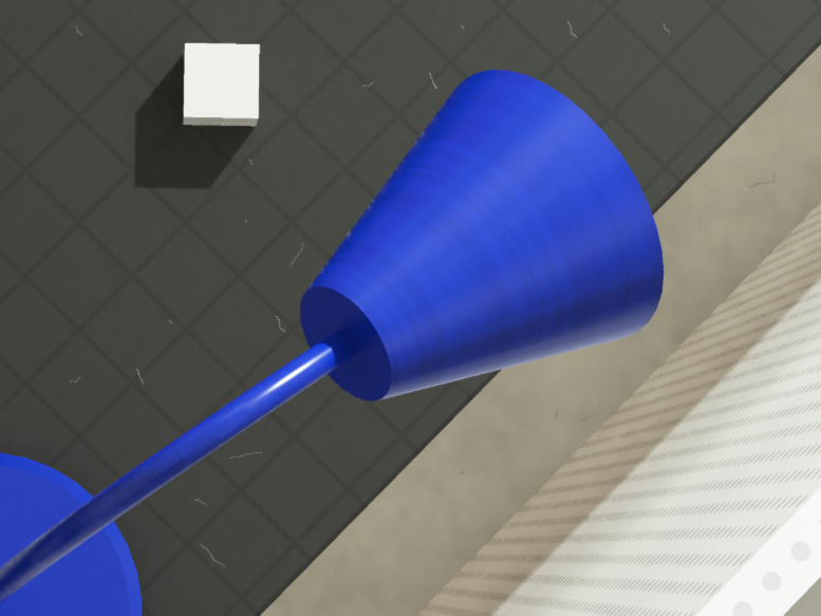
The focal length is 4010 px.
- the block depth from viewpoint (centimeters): 164
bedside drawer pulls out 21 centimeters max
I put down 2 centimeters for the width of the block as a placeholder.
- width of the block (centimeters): 3
